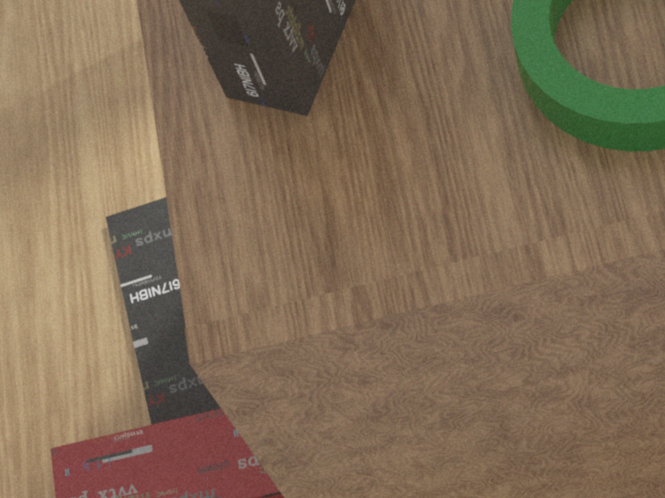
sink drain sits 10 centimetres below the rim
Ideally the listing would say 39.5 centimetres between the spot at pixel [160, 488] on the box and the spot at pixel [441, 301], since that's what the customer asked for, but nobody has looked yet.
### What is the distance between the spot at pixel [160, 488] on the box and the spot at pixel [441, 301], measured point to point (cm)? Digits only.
54.3

